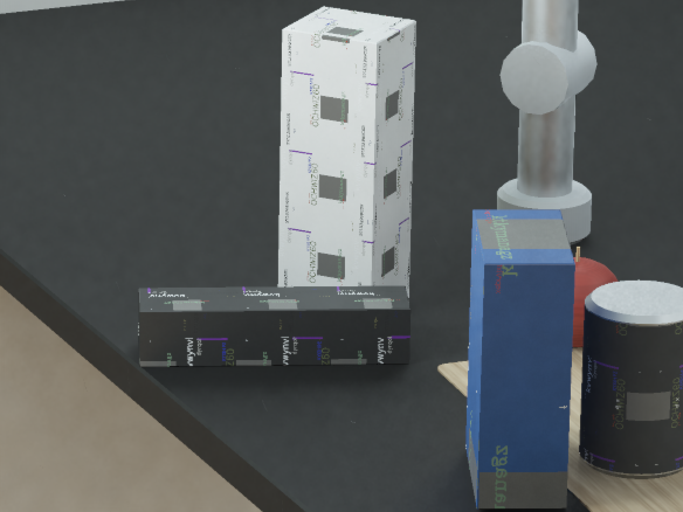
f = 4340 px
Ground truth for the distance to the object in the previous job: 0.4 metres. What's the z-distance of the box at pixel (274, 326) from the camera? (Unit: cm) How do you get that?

True size ~ 18.1 cm
Opposite edges: (138, 327), (409, 324)
Size in pixels = sqrt((409 - 138)**2 + (327 - 324)**2) = 271 px
Distance = focal length * true size / size in pixels = 4340 * 18.1 / 271 = 289.9 cm
